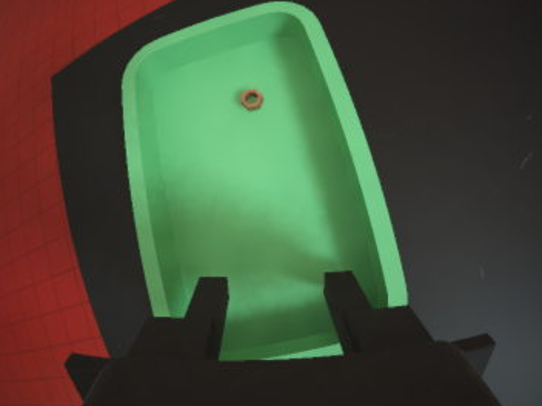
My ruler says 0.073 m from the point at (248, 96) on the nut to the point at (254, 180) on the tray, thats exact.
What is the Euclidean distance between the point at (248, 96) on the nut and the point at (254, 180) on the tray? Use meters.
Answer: 0.073 m
